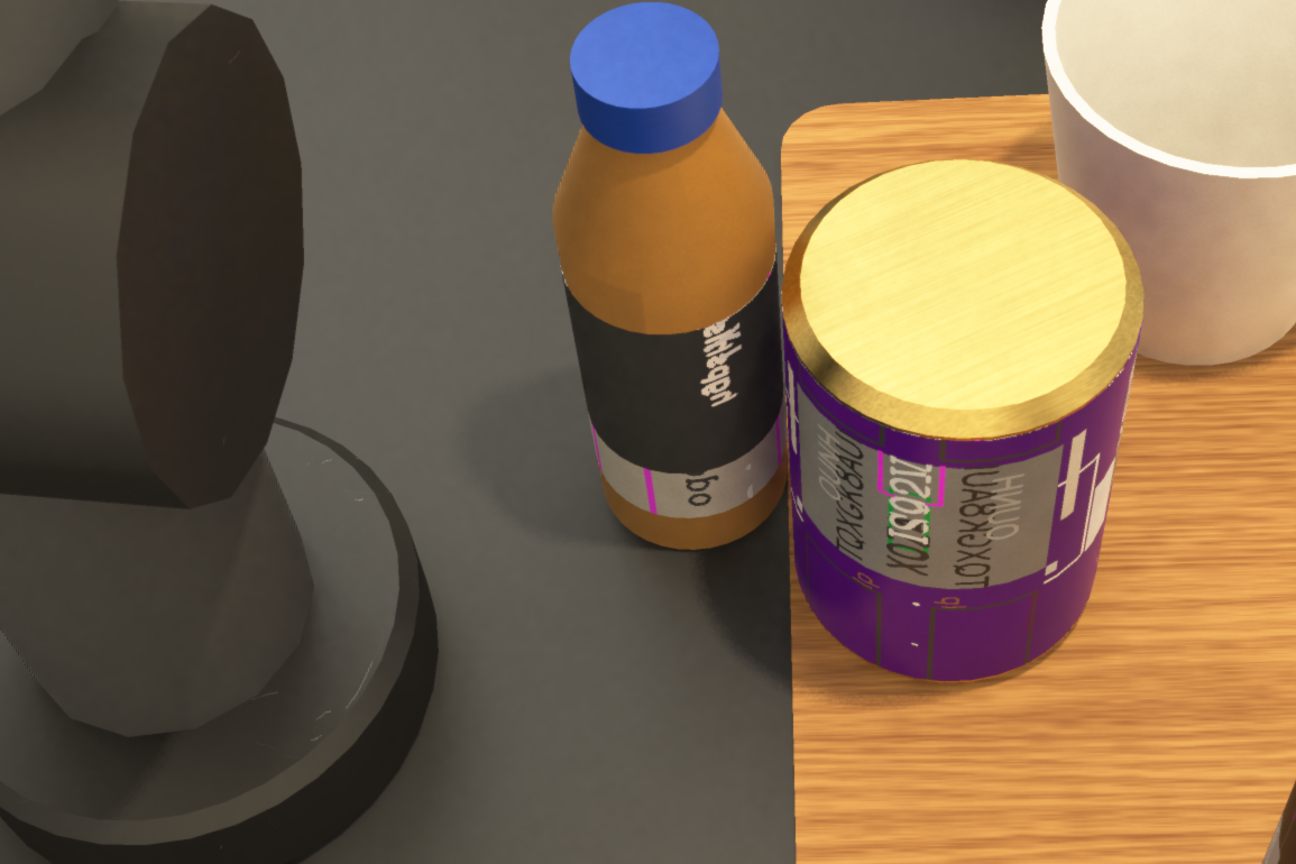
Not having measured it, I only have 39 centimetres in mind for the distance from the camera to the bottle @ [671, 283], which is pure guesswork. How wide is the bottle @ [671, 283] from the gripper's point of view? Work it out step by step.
Depth ≈ 44.1 cm
Endpoints: (563, 282), (777, 269)
Span in pixels = √((777 − 563)² + (282 − 269)²) = 214 px
Focal length ≈ 2000 px
Physical span = depth × span in pixels ÷ focal length = 44.1 × 214 ÷ 2000 = 4.7 cm
